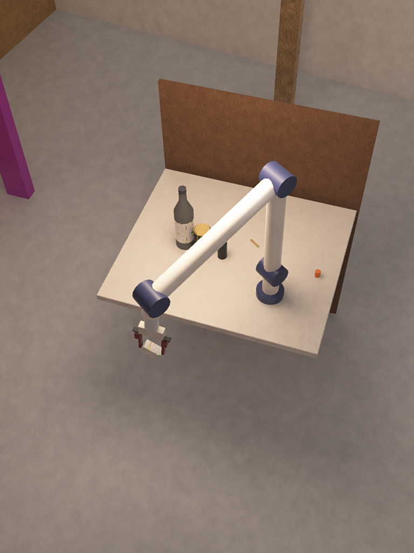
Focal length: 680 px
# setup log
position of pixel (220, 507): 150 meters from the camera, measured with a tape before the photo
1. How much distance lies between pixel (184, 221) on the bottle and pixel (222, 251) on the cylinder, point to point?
Approximately 0.2 meters.
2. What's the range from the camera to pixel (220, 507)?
About 2.83 meters, going by the photo. Is 150 meters a typo?
